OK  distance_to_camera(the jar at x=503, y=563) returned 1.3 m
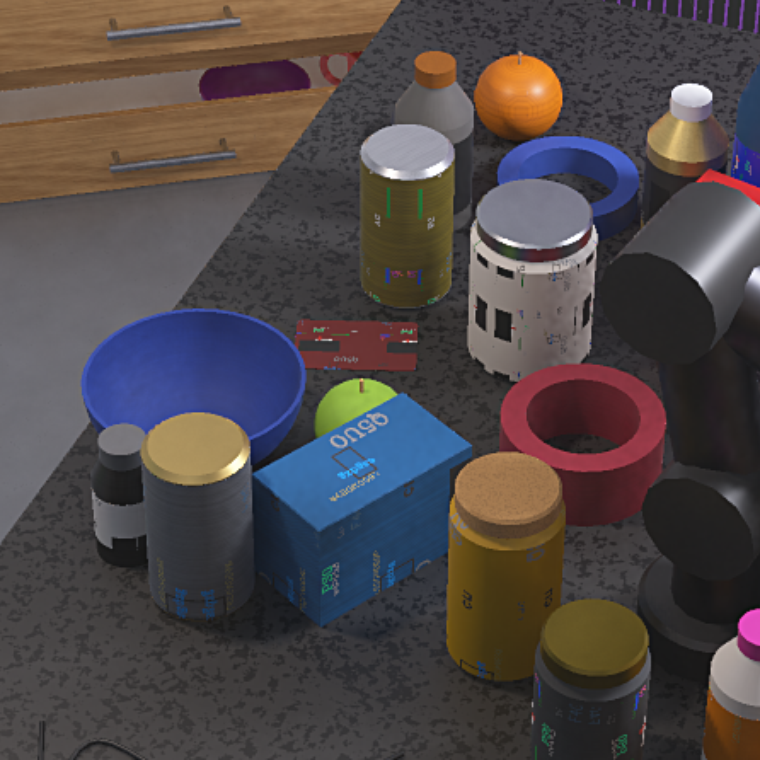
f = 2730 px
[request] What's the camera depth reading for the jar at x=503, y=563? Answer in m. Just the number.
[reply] 1.3
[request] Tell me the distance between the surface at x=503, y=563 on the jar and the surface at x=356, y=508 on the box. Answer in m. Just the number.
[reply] 0.1
